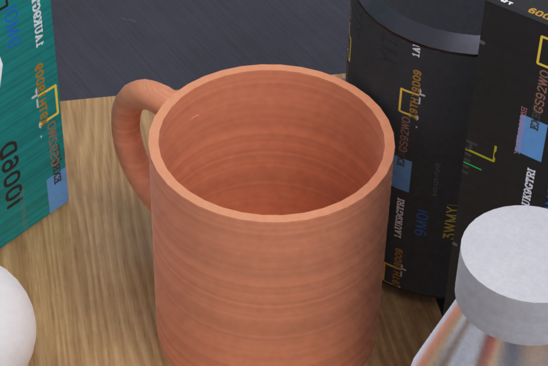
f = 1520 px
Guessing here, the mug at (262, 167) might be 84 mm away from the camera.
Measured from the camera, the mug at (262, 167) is 509 mm away.
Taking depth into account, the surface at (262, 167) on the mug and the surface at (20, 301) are 95 mm apart.
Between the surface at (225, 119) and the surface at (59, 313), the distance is 87 mm.
